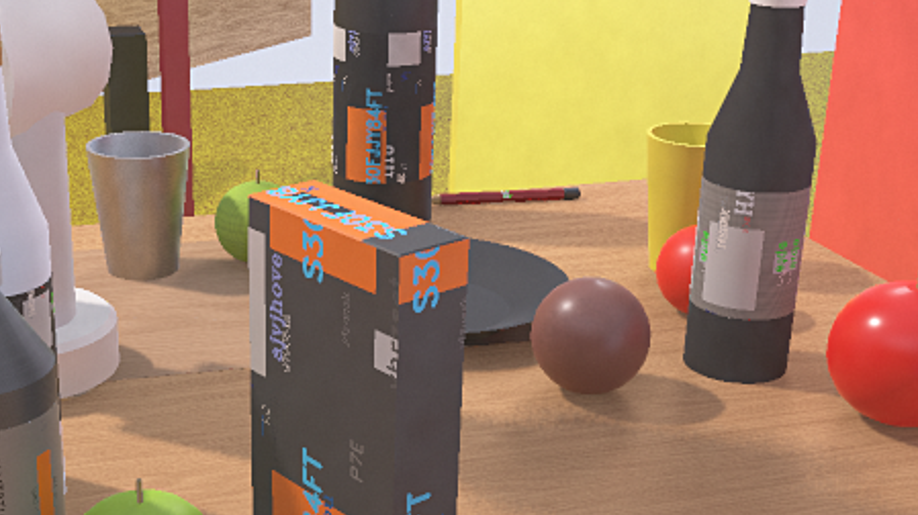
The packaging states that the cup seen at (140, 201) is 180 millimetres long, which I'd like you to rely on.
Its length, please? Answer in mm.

It's 180 millimetres.

